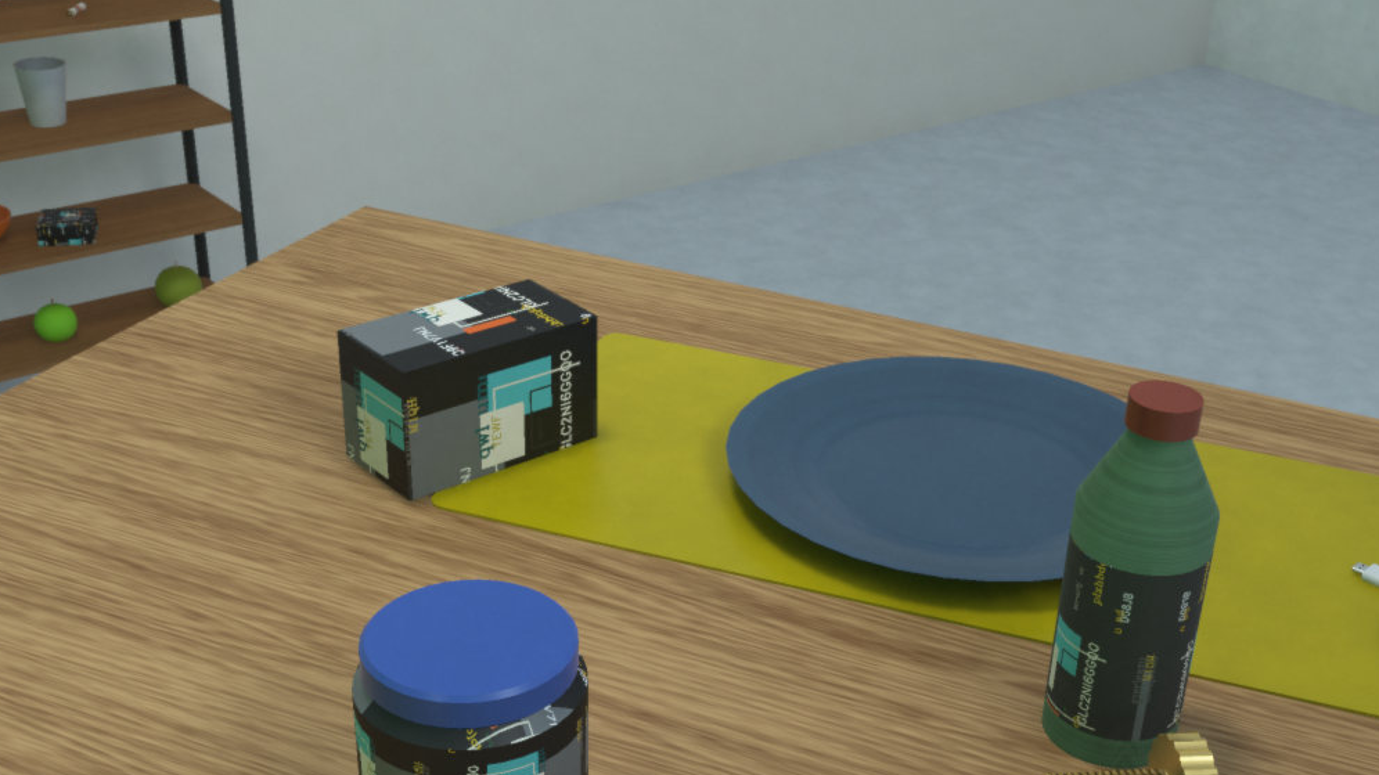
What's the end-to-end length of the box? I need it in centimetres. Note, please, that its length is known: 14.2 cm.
14.2
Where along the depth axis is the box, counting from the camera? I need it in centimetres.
92.7
